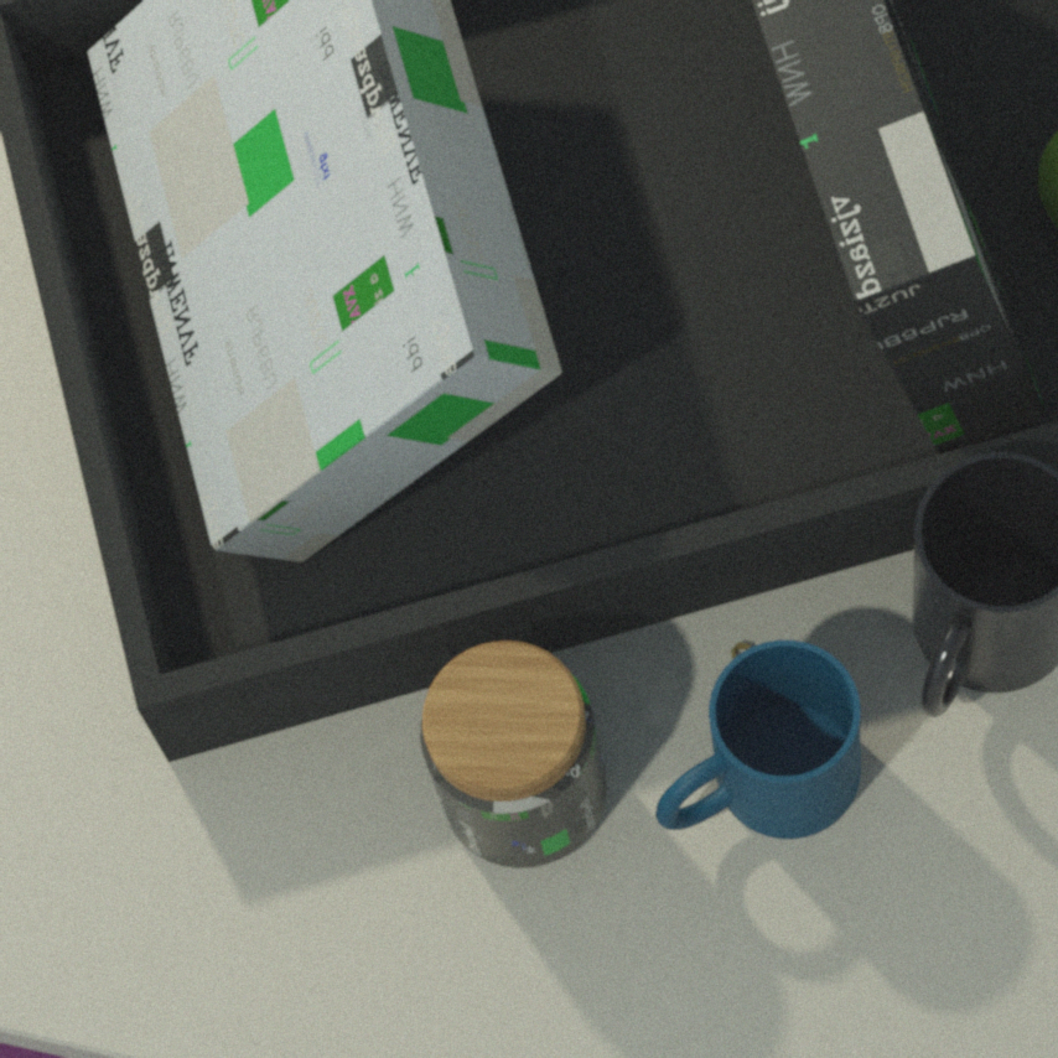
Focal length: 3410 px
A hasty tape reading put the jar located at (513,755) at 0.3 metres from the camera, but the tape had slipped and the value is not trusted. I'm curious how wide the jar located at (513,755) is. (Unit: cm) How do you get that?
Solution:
Distance: about 152.4 cm
Endpoints: (433, 784), (594, 725)
Span in the image = sqrt((594 - 433)^2 + (784 - 725)^2) = 171 px
Real span = distance * span in the image / focal length = 152.4 * 171 / 3410 = 7.6 cm
